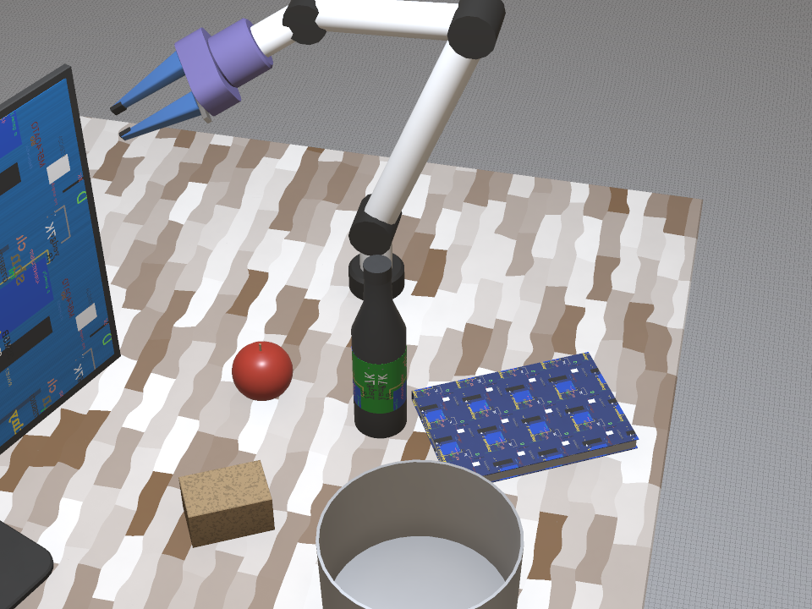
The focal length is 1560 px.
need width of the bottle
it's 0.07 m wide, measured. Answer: 0.07 m
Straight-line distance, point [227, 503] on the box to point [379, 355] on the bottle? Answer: About 0.27 m
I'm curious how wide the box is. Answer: About 0.11 m
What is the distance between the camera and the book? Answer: About 2.1 m
